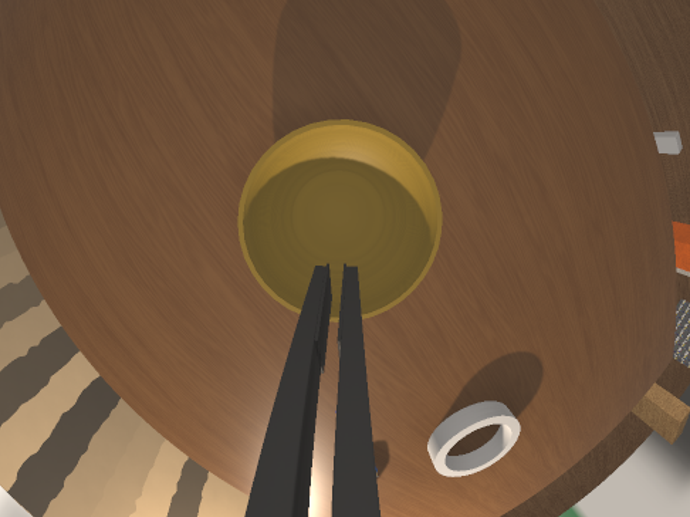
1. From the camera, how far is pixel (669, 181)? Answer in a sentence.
Pixel (669, 181) sits about 105.8 cm away.
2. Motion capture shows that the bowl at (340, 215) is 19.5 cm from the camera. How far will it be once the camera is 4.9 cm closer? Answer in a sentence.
That would be 14.6 cm.
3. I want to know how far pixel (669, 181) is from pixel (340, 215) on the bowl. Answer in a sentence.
It comes to 224.7 cm.
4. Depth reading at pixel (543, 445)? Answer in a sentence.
The camera is 30.2 cm from pixel (543, 445).
